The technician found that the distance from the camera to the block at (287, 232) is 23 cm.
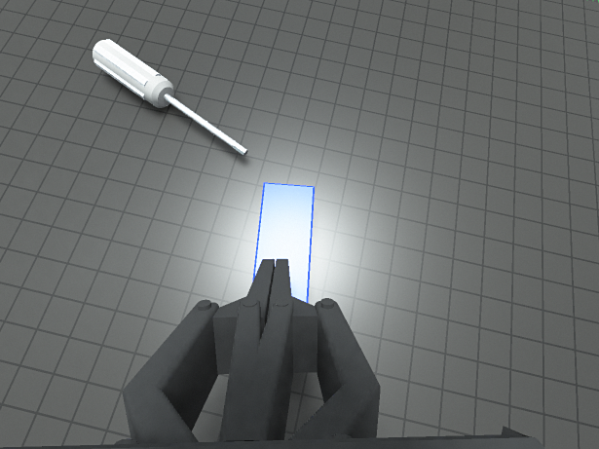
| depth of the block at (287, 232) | 23 cm. |
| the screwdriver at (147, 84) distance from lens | 28 cm. |
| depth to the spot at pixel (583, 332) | 25.3 cm. |
